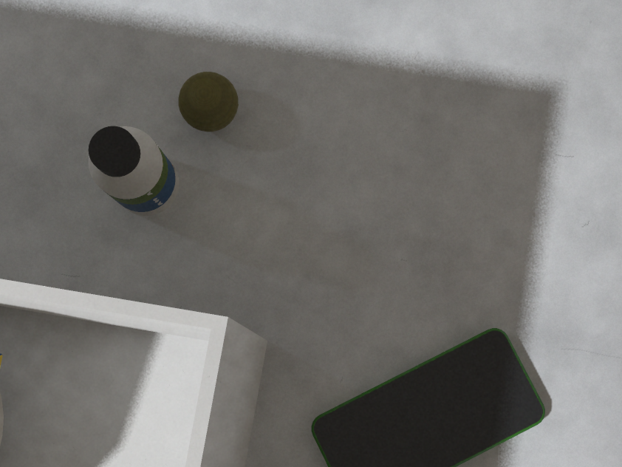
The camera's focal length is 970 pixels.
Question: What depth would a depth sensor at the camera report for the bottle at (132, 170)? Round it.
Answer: 63 centimeters

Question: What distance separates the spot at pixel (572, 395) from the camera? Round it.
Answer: 68 centimeters

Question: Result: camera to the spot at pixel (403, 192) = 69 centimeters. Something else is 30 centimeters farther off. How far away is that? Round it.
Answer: 99 centimeters

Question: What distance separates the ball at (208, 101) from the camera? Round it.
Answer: 66 centimeters

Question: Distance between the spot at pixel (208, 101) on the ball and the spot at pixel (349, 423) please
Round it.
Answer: 24 centimeters

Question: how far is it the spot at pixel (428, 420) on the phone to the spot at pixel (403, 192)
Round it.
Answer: 16 centimeters

